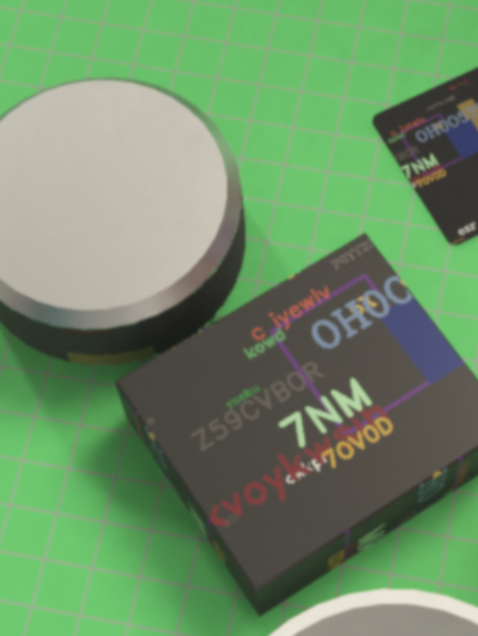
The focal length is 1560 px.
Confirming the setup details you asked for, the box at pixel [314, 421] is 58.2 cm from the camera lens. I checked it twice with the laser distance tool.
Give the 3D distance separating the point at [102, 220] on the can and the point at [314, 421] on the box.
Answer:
11.6 cm
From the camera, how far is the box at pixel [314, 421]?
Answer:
58.2 cm
